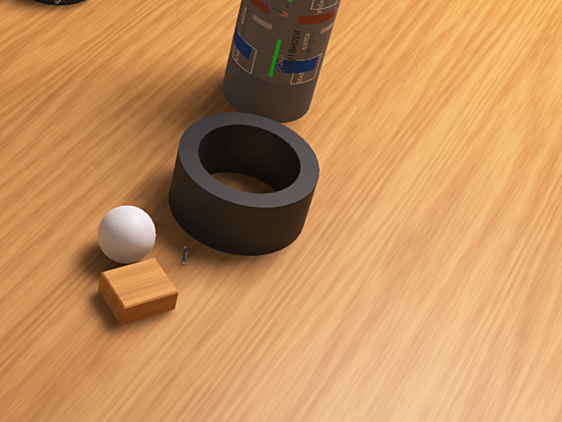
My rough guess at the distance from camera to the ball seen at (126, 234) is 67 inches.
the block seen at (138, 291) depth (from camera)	32.1 inches
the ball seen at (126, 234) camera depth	32.7 inches
